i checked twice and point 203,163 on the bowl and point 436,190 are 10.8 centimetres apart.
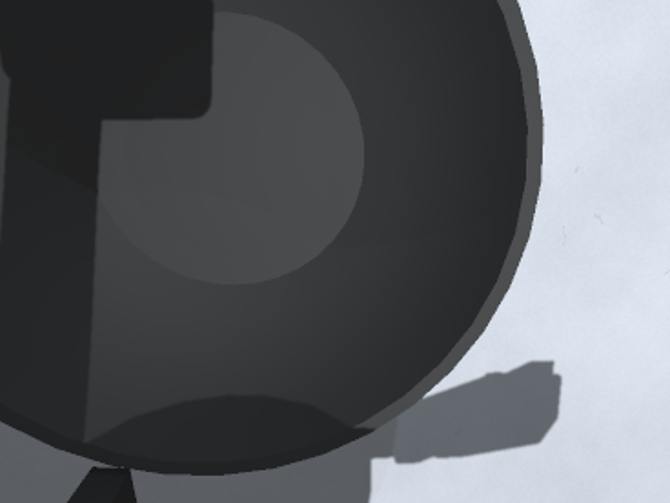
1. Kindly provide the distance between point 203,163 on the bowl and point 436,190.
10.8 centimetres
